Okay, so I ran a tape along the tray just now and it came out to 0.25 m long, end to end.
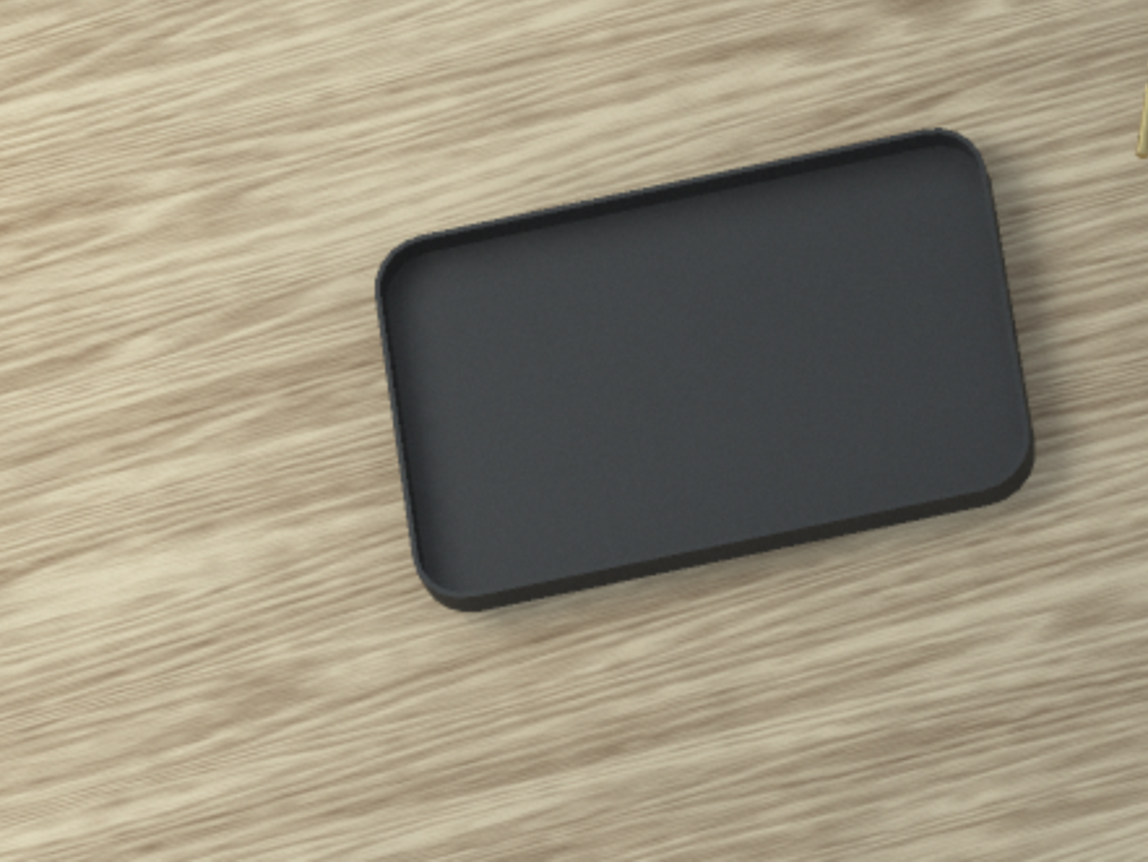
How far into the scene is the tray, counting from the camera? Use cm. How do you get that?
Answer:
Physical span ≈ 25.0 cm (from the question)
Endpoints: (397, 434), (1011, 305)
Span in pixels = sqrt((1011 - 397)^2 + (434 - 305)^2) = 627 px
Focal length ≈ 13000 px
Distance = focal length * physical span / span in pixels = 13000 * 25.0 / 627 = 518.3 cm
